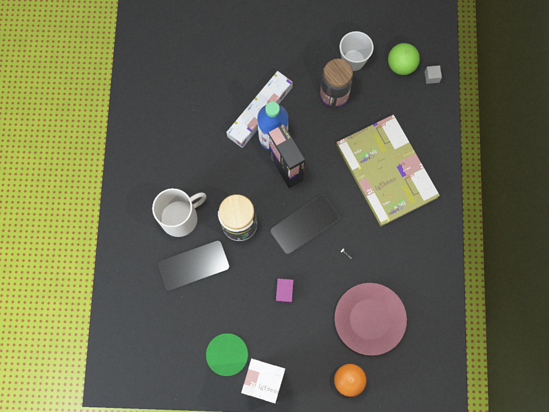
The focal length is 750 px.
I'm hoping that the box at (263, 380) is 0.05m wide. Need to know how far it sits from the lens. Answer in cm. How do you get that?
Actual size ≈ 6.8 cm
Endpoints: (246, 376), (279, 385)
Apparent size = √((279 - 246)² + (385 - 376)²) = 34 px
Distance = focal length · actual size / apparent size = 750 · 6.8 / 34 = 150.0 cm
